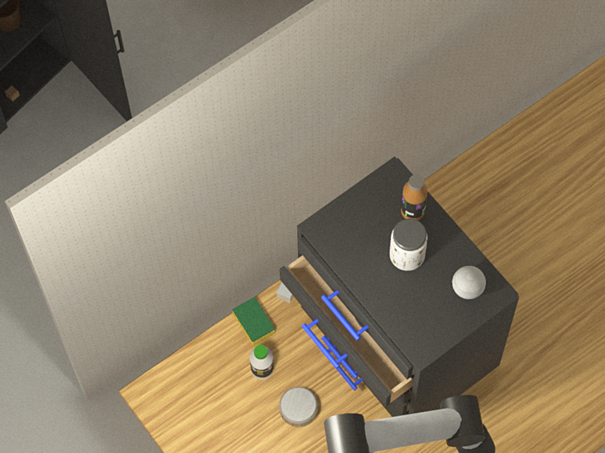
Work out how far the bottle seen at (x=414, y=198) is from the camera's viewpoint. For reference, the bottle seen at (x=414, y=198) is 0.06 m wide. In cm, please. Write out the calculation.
True size: about 6.0 cm, as given
Edge pixels: (402, 195), (426, 198)
Apparent size = sqrt((426 - 402)^2 + (198 - 195)^2) = 24 px
Focal length: about 1740 px
Distance from the camera = focal length * true size / apparent size = 1740 * 6.0 / 24 = 435.0 cm
